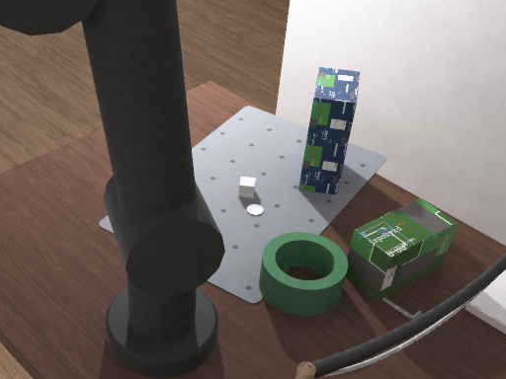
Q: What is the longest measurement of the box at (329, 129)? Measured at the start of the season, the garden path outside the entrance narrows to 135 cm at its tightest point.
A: About 18 cm
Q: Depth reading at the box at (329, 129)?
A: About 101 cm
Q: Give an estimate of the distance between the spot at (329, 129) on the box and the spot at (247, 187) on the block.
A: About 14 cm
